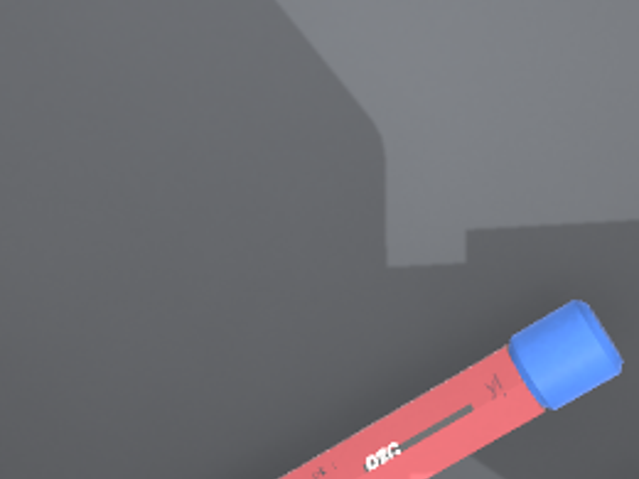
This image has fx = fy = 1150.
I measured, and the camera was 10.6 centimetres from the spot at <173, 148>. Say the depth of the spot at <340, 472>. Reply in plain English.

The scene depth at the spot at <340, 472> is 11.4 centimetres.

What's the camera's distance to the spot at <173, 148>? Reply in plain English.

The spot at <173, 148> is at a depth of 10.6 centimetres.

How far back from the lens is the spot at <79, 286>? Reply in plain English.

The range from the camera to the spot at <79, 286> is 11.2 centimetres.

